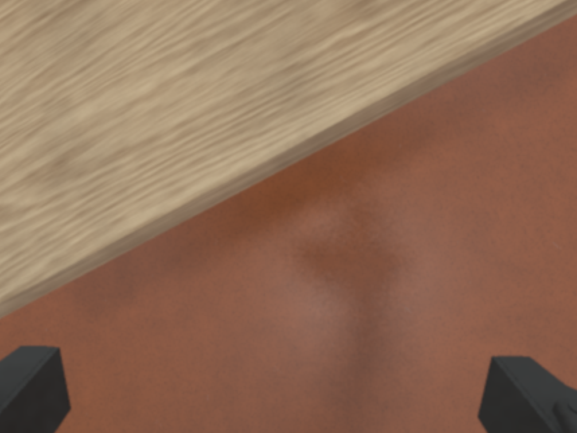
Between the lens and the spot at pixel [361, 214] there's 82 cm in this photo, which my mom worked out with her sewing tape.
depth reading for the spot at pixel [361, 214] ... 82 cm
